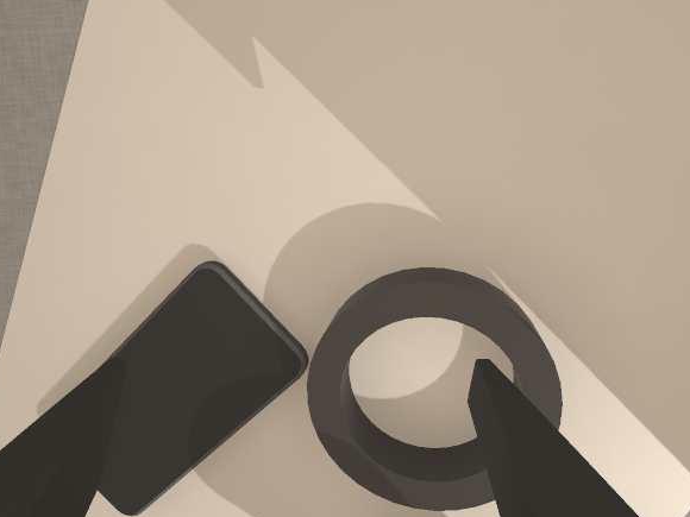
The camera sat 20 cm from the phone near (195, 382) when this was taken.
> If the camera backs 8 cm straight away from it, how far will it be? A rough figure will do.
28 cm
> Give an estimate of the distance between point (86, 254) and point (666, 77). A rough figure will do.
23 cm
